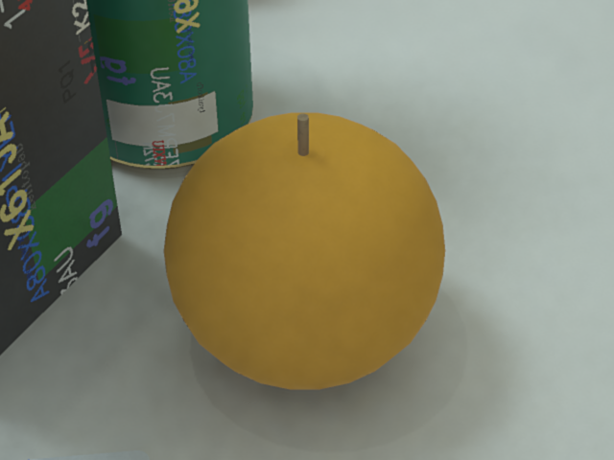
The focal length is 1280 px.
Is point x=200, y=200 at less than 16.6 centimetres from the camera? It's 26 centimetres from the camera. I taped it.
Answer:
No
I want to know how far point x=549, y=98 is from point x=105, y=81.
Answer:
Approx. 12.5 centimetres
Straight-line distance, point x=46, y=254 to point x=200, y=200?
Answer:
Approx. 5.3 centimetres
